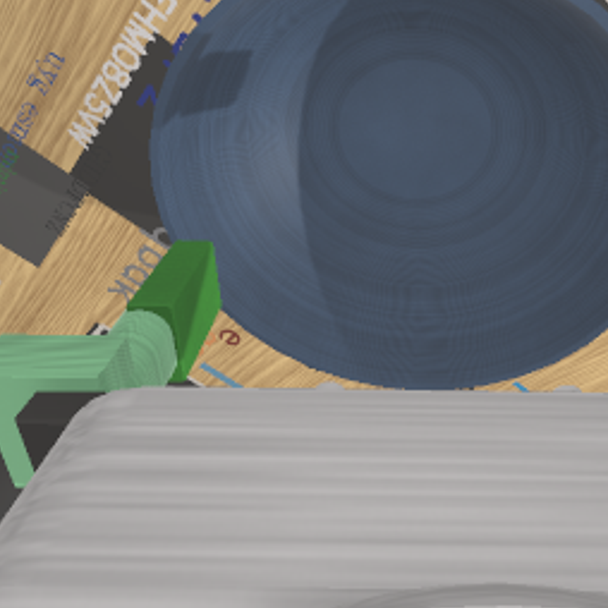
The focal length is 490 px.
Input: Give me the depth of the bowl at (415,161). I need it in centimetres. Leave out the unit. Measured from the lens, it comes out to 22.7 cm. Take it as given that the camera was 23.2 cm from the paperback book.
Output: 22.7
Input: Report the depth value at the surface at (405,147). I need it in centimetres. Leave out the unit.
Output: 22.3
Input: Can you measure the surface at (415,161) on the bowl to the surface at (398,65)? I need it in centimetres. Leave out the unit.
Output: 4.9
